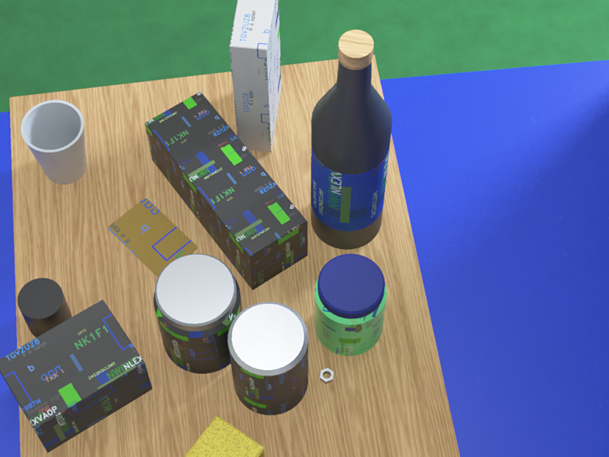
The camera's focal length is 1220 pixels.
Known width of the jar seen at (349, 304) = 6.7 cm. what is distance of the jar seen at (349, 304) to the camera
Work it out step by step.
True size = 6.7 cm (from the question)
Endpoints: (315, 303), (385, 305)
Size in pixels = √((385 − 315)² + (305 − 303)²) = 70 px
Depth = focal length × true size ÷ size in pixels = 1220 × 6.7 ÷ 70 = 116.8 cm
